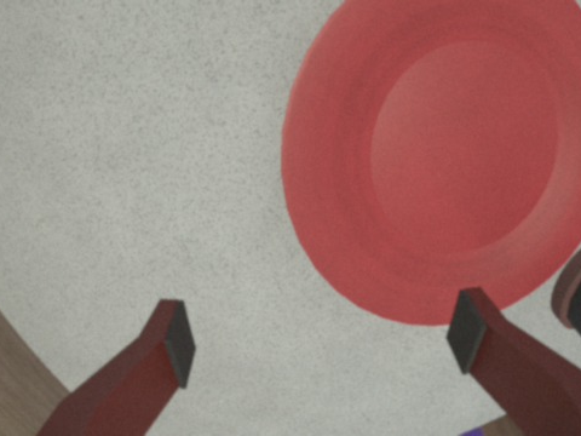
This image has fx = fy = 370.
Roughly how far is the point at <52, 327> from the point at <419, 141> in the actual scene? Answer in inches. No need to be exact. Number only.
12
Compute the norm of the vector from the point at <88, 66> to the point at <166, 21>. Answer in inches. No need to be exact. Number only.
2
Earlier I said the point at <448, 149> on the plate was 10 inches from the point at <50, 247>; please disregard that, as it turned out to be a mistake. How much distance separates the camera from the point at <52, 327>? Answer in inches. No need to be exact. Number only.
10
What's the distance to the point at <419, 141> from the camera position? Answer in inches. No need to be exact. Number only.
8
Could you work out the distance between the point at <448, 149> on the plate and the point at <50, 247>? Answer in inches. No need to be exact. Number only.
11
